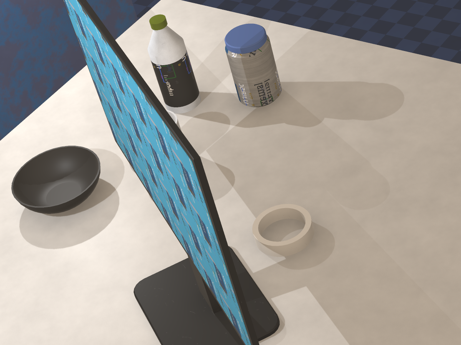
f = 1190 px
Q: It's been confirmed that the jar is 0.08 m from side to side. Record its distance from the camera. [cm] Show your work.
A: True size = 8.0 cm (from the question)
Edge pixels: (230, 70), (274, 60)
Size in the image = √((274 − 230)² + (70 − 60)²) = 45 px
Depth = focal length × true size ÷ size in the image = 1190 × 8.0 ÷ 45 = 211.6 cm
